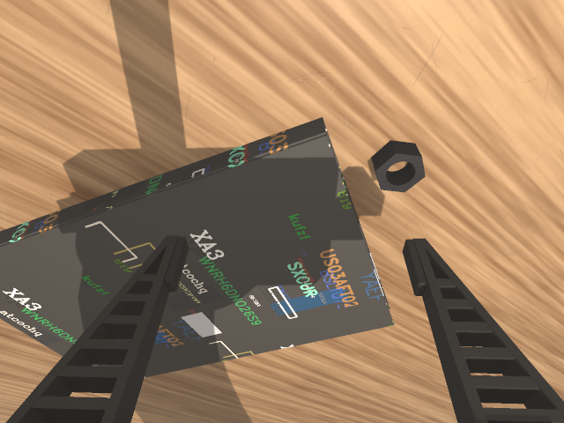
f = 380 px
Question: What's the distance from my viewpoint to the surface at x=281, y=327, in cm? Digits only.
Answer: 23.7

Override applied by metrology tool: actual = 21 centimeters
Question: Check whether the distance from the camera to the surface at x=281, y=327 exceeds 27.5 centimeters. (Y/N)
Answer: N.

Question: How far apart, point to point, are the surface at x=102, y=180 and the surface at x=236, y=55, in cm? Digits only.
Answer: 7.6

